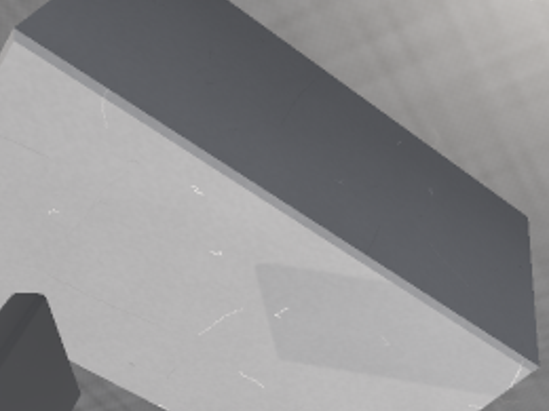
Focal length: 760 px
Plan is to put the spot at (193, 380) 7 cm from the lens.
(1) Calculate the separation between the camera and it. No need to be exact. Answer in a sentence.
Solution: The camera depth at the spot at (193, 380) is 12 cm.
